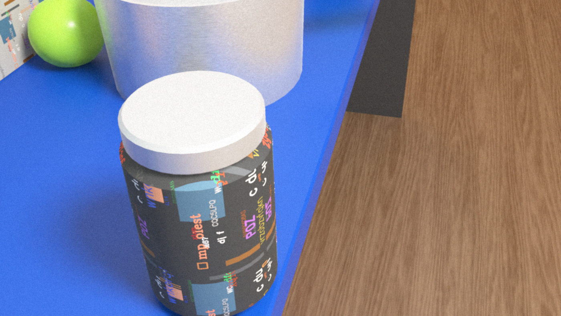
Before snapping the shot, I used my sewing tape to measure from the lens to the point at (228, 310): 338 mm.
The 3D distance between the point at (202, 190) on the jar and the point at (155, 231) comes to 43 mm.
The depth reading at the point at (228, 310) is 338 mm.
